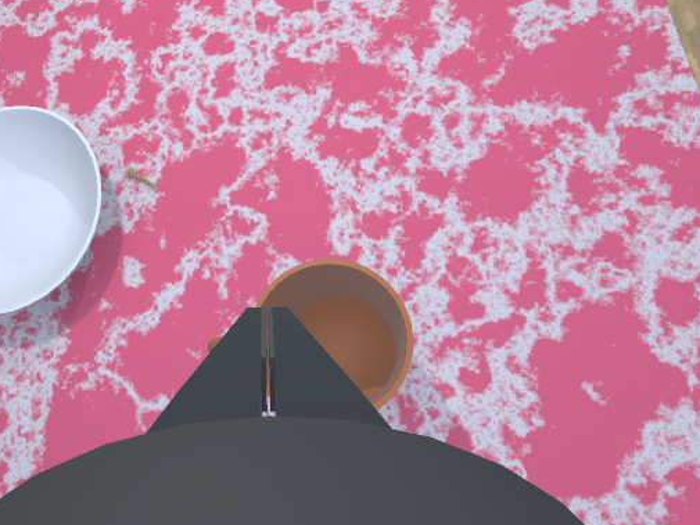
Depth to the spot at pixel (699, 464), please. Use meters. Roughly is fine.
Along the camera's viewing axis, the spot at pixel (699, 464) is 0.35 metres out.
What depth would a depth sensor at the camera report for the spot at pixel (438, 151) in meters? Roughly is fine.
Relative to the camera, the spot at pixel (438, 151) sits at a depth of 0.4 metres.
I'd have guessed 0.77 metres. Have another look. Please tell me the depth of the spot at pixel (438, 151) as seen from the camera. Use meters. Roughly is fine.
The depth at the spot at pixel (438, 151) is 0.4 metres.
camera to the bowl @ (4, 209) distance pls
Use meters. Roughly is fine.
Along the camera's viewing axis, the bowl @ (4, 209) is 0.4 metres out.
